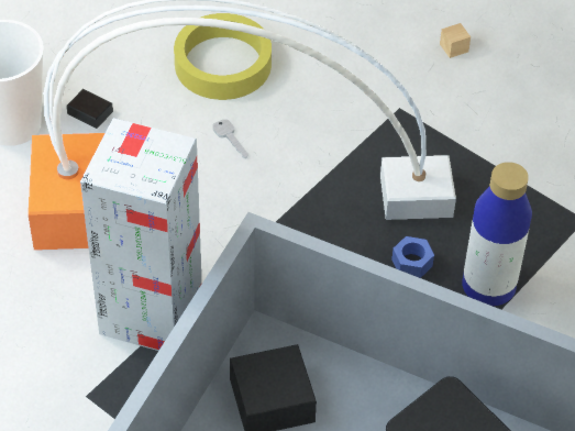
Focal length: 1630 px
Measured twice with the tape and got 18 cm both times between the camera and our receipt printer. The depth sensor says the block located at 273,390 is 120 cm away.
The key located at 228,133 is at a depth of 140 cm.
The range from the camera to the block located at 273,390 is 120 cm.
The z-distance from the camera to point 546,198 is 136 cm.
